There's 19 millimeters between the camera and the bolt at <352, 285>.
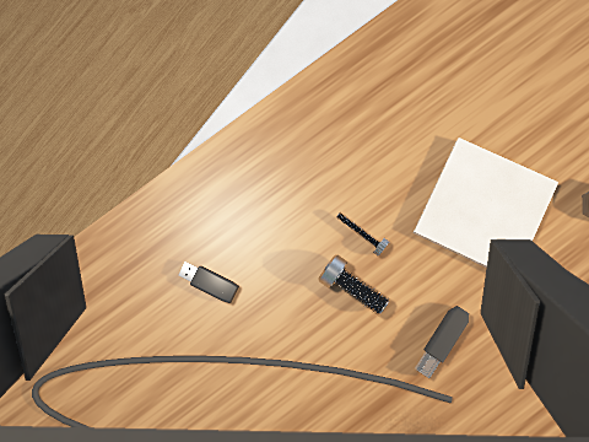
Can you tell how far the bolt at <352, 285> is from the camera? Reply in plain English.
I think there's been a mix-up: it looks like 395 millimeters, not 19 millimeters.

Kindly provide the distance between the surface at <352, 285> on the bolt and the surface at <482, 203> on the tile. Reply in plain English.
Looks like 118 millimeters.

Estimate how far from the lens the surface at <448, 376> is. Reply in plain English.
399 millimeters, roughly.

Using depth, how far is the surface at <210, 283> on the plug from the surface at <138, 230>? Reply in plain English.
I'd say 76 millimeters.

